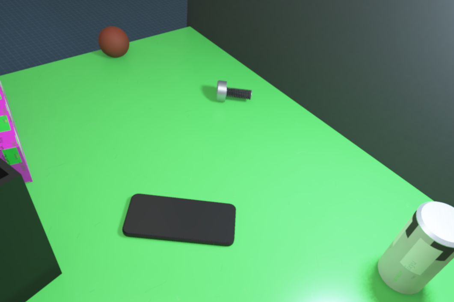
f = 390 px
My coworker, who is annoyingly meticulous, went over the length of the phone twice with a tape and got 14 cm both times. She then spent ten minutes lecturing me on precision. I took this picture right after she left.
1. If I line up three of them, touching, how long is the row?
That would be 42 cm.
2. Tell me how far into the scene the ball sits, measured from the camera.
The camera is 69.4 cm from the ball.
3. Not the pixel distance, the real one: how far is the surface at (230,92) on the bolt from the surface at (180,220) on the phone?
It comes to 28.4 cm.
